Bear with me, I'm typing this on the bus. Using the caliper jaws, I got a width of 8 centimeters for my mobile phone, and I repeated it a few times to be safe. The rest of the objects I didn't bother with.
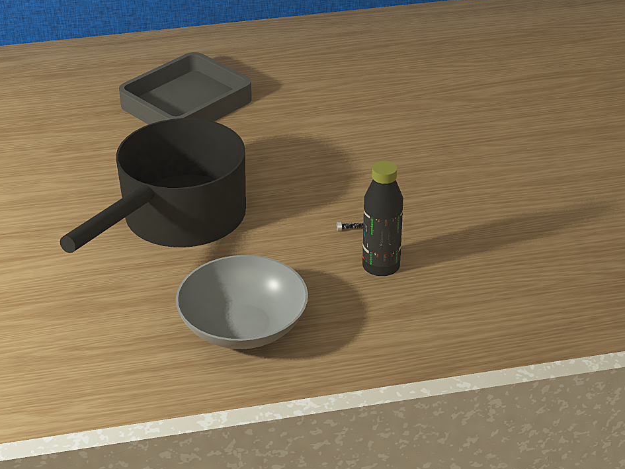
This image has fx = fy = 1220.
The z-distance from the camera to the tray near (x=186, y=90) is 191 centimeters.
